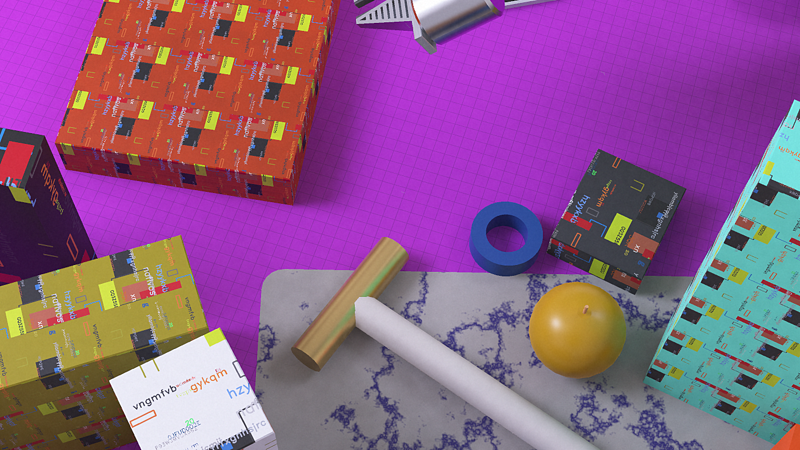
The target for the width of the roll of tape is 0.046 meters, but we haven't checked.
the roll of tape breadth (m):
0.053
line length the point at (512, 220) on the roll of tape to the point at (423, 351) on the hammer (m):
0.134
